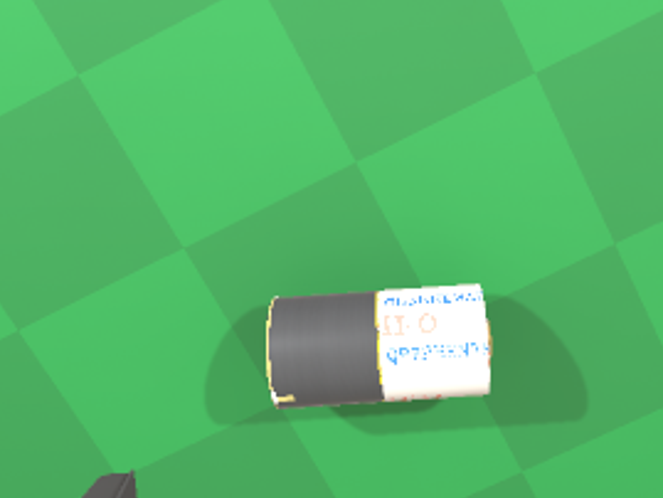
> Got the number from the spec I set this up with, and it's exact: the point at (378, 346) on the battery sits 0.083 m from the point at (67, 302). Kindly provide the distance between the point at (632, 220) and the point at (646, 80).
0.036 m.
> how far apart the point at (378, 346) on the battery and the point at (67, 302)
0.083 m.
